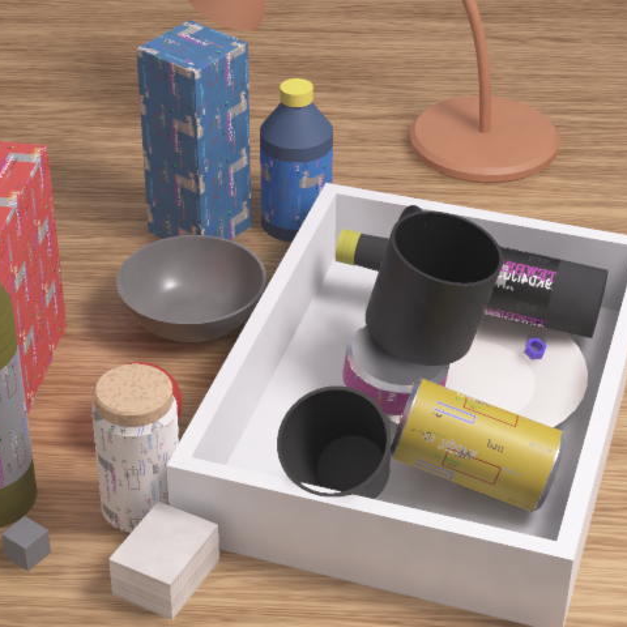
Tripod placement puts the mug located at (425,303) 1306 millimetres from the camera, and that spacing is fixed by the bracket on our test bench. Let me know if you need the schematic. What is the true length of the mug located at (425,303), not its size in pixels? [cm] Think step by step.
Depth = 130.6 cm (from the question)
Endpoints: (409, 361), (457, 216)
Span in pixels = sqrt((457 - 409)^2 + (361 - 216)^2) = 153 px
Focal length: about 1610 px
Actual span = depth * span in pixels / focal length = 130.6 * 153 / 1610 = 12.4 cm
